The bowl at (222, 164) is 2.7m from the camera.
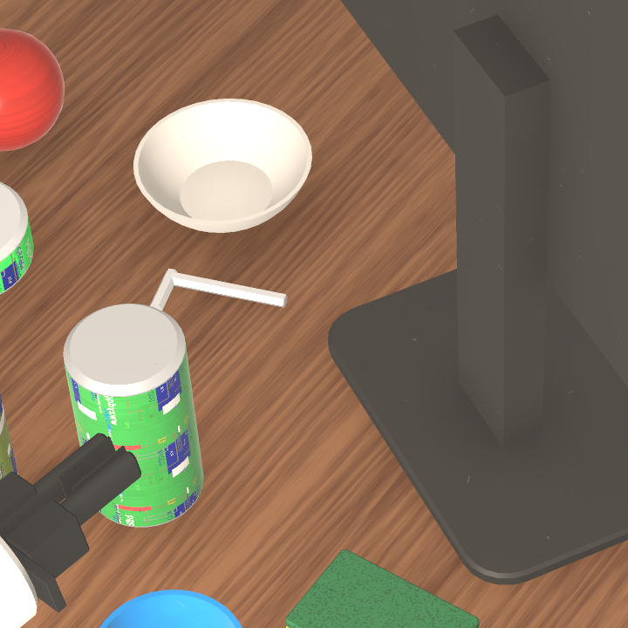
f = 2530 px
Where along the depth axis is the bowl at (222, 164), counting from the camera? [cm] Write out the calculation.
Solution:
Depth = 270.0 cm (as stated)
So the depth is 270.0 cm.
